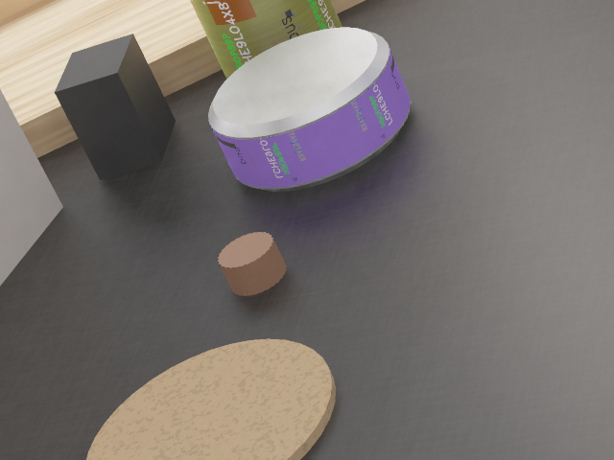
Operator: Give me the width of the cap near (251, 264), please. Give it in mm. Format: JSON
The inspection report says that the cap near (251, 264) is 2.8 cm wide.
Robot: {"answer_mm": 28}
